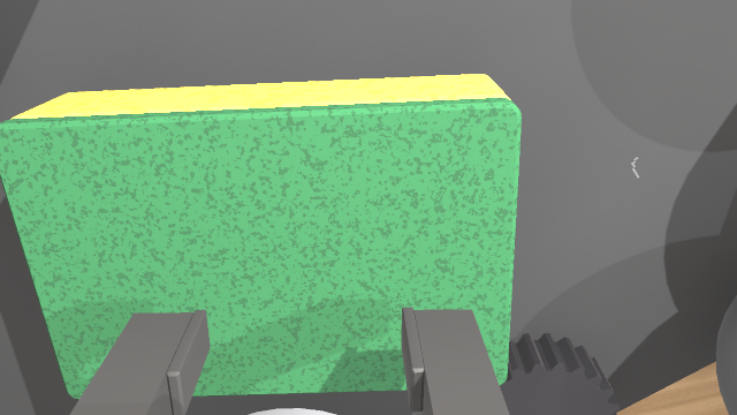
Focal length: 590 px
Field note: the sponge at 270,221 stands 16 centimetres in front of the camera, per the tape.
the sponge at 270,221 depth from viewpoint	16 centimetres
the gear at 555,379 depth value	20.9 centimetres
